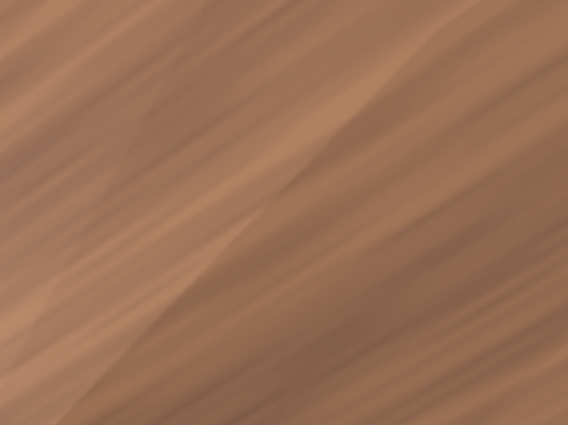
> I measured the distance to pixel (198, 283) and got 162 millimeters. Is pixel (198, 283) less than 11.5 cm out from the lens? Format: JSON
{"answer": false}
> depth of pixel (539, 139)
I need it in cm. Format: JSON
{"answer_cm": 15.8}
